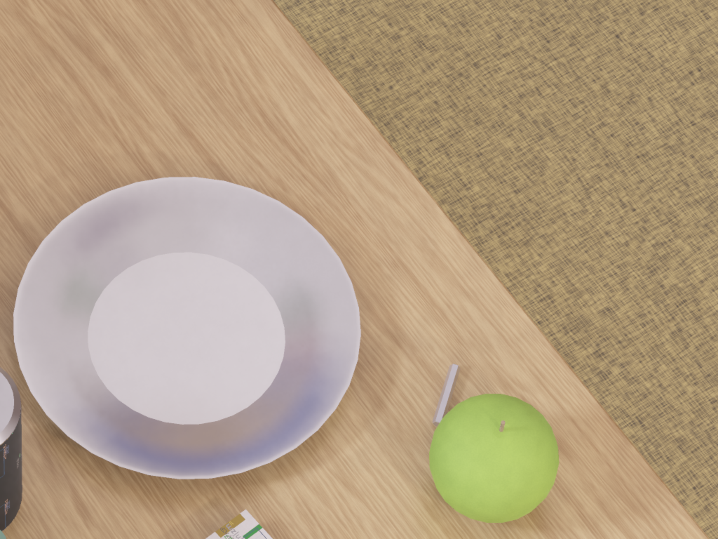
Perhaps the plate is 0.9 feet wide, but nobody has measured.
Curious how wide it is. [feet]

about 0.7 feet

